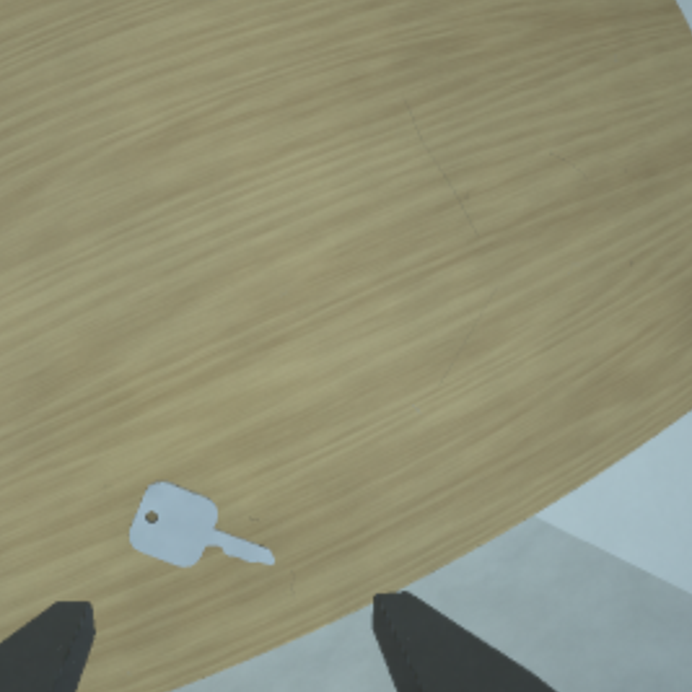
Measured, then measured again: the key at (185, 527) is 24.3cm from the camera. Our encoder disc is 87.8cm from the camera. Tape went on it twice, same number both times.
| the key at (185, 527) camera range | 24.3cm. |
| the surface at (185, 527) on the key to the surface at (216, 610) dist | 4.3cm. |
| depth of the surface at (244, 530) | 25.5cm. |
